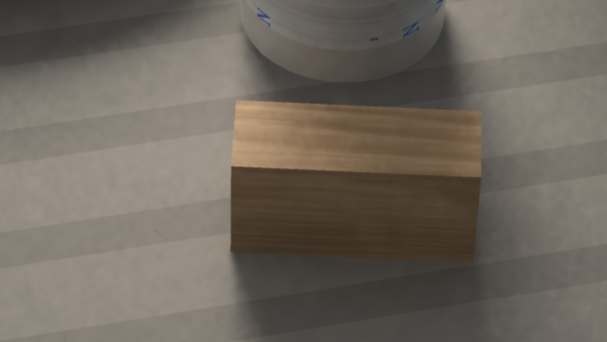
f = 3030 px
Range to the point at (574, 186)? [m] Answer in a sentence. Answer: It's 0.981 m away.
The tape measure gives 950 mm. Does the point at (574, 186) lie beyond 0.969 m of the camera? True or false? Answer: False.
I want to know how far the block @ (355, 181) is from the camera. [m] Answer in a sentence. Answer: The depth is 0.903 m.
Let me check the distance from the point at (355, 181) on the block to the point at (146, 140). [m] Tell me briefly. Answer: 0.088 m
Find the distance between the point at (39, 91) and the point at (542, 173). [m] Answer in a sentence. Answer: It comes to 0.163 m.
